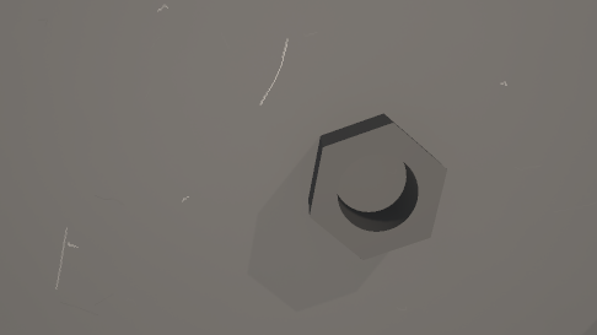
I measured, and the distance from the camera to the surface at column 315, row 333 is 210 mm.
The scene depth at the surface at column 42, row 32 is 186 mm.
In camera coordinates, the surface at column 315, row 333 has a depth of 210 mm.
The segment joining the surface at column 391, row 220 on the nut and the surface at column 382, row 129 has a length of 32 mm.
